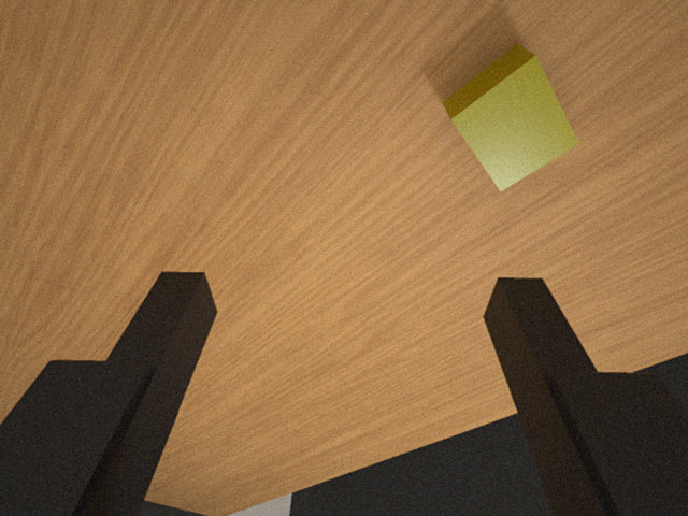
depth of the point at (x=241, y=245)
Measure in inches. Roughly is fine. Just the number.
10

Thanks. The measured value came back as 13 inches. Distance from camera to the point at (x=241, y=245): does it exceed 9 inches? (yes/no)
Yes

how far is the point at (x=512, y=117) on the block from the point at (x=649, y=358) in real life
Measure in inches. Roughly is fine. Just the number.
15

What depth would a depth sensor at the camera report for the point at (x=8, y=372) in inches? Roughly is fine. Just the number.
19

